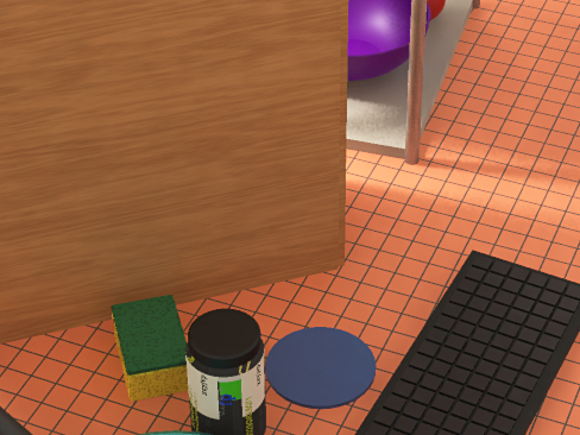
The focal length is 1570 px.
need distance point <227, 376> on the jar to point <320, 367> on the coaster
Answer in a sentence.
Measured point to point, point <227, 376> on the jar and point <320, 367> on the coaster are 16 centimeters apart.

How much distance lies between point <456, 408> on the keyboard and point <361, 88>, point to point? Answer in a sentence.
A straight line from point <456, 408> on the keyboard to point <361, 88> would be 50 centimeters long.

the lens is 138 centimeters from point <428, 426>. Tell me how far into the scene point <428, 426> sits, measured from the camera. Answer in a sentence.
Point <428, 426> has a depth from the camera of 138 centimeters.

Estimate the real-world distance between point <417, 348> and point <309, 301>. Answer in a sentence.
The Euclidean distance from point <417, 348> to point <309, 301> measures 13 centimeters.

